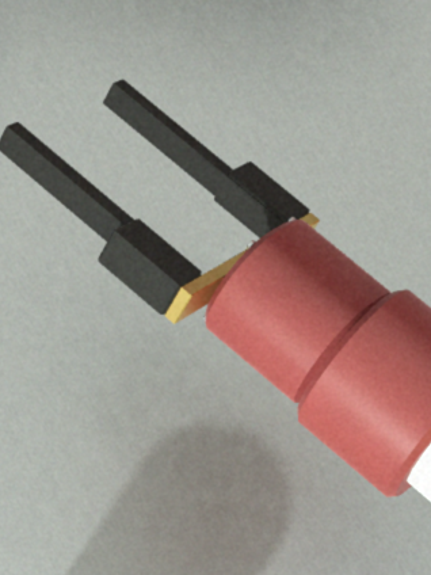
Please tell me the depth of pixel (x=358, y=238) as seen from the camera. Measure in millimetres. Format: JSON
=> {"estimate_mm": 1127}
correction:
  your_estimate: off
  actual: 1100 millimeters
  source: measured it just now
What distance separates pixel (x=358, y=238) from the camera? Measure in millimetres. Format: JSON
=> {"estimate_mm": 1100}
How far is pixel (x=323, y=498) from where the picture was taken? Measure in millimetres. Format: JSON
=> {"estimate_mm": 1065}
